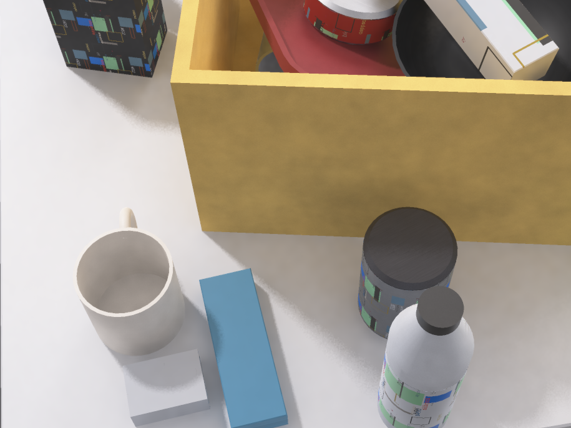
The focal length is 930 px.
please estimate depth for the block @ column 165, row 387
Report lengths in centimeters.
about 75.9 centimetres
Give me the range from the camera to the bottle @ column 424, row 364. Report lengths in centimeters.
about 63.3 centimetres
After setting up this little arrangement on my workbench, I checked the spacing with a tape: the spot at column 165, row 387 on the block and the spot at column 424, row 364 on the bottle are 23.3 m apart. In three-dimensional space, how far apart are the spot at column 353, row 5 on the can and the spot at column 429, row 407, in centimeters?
about 33.6 centimetres
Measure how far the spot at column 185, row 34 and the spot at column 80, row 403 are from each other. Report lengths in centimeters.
about 32.1 centimetres
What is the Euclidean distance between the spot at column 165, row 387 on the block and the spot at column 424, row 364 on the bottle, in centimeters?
It looks closer to 23.3 centimetres, so I'd double-check that 23.3 m.
